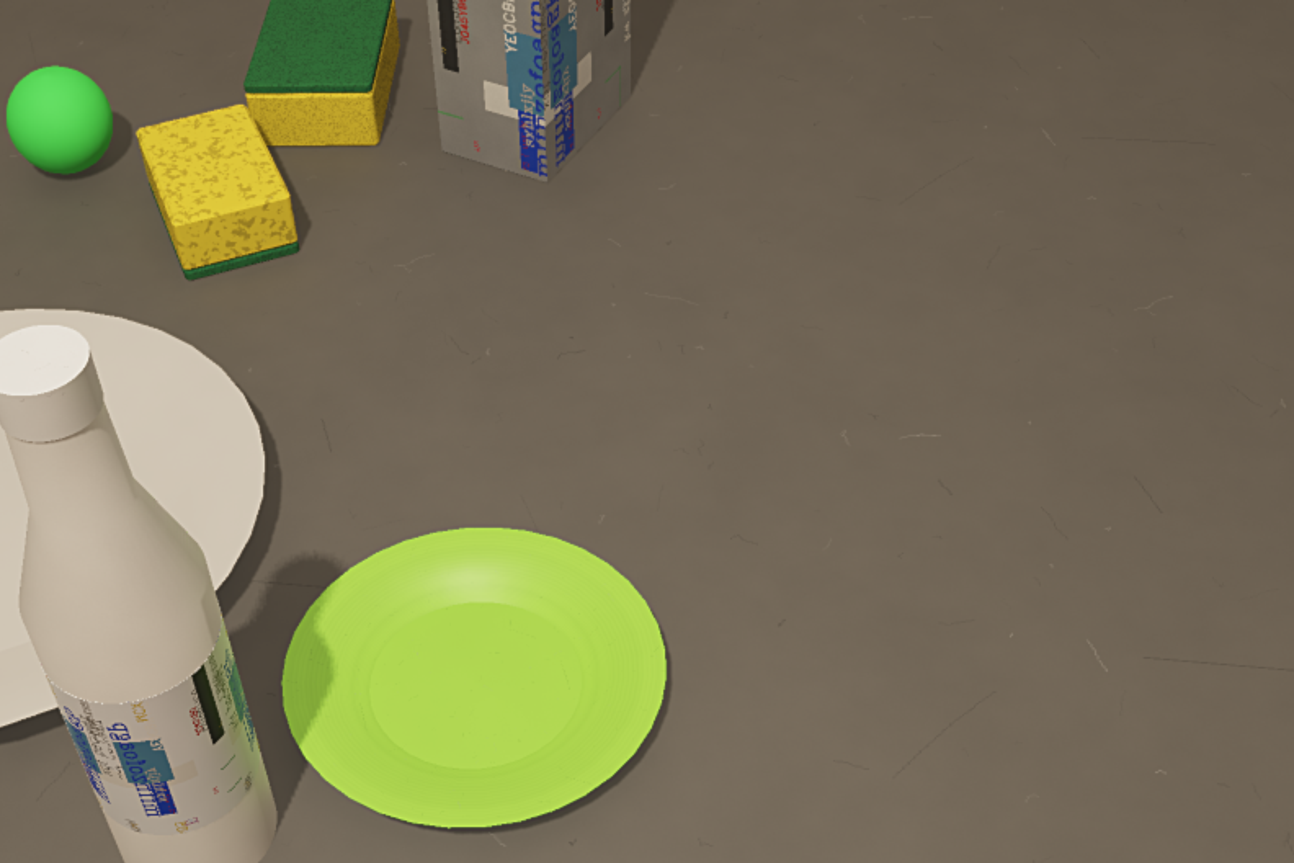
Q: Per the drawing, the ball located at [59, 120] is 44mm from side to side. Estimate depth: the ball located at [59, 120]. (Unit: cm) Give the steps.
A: True size ≈ 4.4 cm (from the question)
Edge pixels: (7, 120), (111, 120)
Apparent size = 111 - 7 = 104 px
Focal length ≈ 1650 px
Distance from the camera = focal length · true size / apparent size = 1650 · 4.4 / 104 = 69.8 cm
